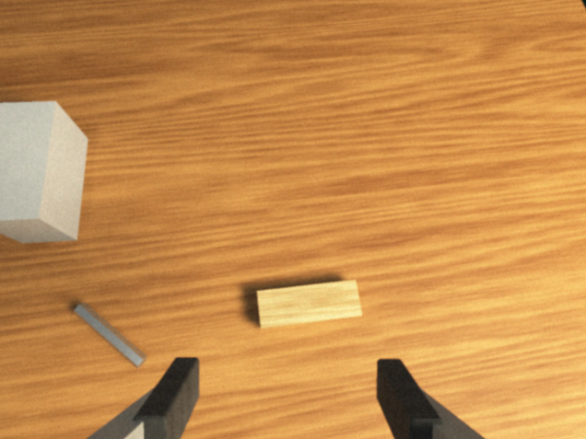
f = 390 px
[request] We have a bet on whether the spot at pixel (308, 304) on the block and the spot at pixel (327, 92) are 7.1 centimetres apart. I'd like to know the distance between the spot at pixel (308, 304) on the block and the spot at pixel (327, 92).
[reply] 16.9 centimetres
